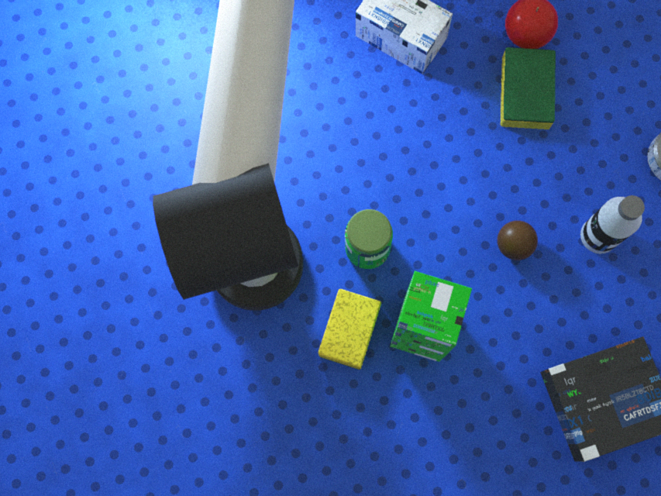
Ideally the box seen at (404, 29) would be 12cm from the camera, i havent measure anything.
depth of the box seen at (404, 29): 124cm
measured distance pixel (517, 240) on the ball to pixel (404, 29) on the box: 34cm
